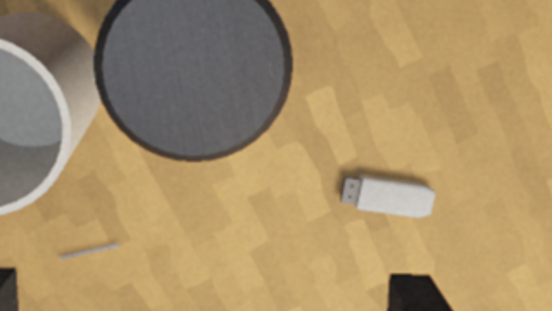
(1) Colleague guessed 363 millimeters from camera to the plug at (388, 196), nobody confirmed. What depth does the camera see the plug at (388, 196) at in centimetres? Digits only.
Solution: 38.7
